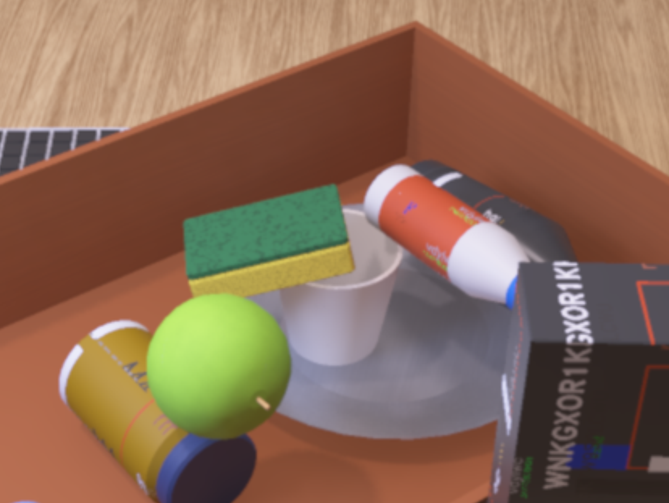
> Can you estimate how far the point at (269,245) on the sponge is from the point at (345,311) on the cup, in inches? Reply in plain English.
About 2.9 inches.
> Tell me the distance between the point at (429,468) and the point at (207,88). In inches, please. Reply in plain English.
Around 19 inches.
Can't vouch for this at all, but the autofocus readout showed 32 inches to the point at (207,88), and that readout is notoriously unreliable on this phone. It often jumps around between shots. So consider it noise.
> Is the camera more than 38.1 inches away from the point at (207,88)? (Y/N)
Y
